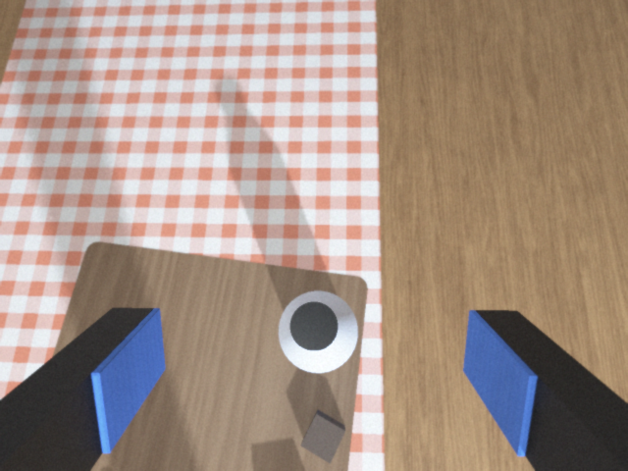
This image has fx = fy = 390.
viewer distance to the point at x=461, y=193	121.1 cm.
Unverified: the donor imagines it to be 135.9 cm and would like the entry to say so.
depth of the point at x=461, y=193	121.1 cm.
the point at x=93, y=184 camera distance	49.4 cm.
